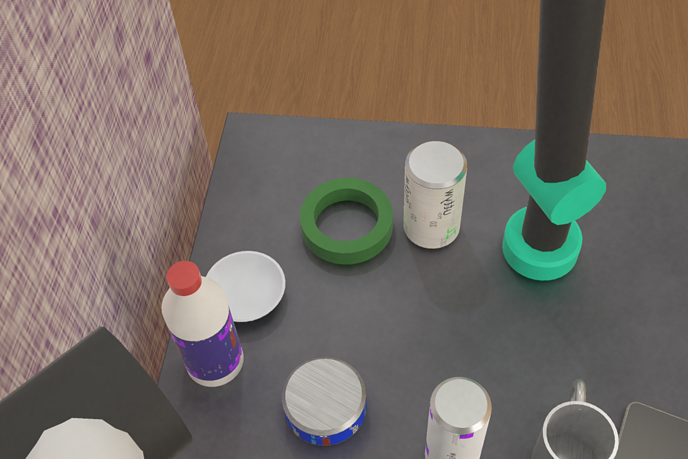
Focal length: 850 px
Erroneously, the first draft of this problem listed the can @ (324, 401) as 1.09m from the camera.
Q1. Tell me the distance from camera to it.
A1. 0.85m

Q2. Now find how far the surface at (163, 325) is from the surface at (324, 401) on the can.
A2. 0.3m

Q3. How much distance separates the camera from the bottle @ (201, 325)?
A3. 0.801m

